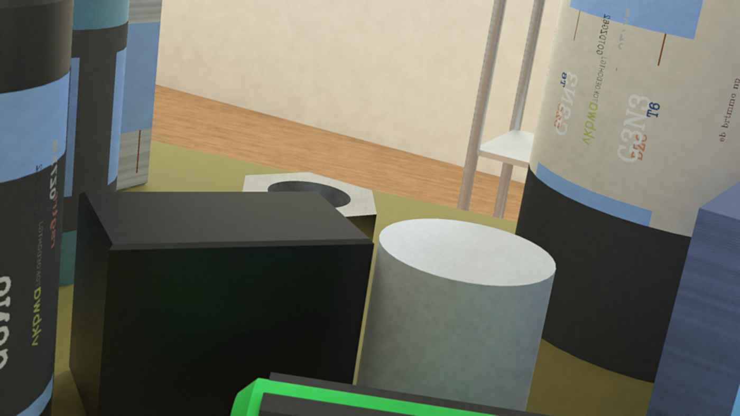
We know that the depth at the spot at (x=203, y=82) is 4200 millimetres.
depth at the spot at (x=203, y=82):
4200 millimetres
